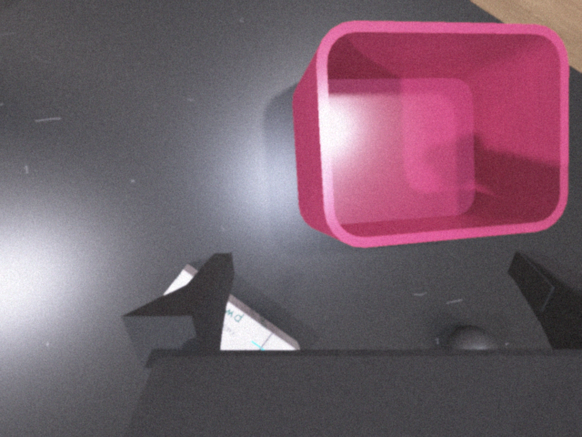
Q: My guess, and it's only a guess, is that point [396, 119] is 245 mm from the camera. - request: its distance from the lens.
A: 302 mm.
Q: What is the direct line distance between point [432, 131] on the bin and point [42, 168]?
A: 330 mm.
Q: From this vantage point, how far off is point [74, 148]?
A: 264 mm.
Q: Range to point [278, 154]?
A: 290 mm.
